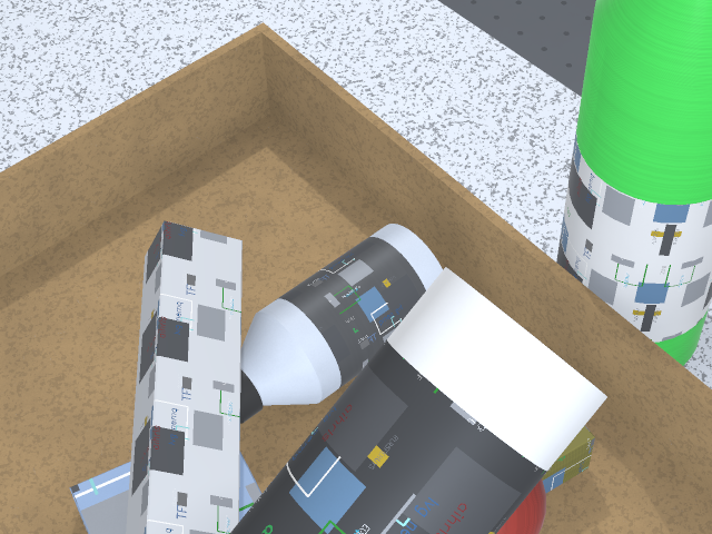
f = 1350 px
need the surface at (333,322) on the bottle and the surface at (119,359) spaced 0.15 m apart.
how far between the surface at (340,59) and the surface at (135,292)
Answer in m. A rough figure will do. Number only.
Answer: 0.24
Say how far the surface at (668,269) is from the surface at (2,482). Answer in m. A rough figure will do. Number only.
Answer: 0.37
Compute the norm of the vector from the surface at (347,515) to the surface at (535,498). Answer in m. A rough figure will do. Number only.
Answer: 0.12
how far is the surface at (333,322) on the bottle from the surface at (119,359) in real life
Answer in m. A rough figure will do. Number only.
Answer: 0.14
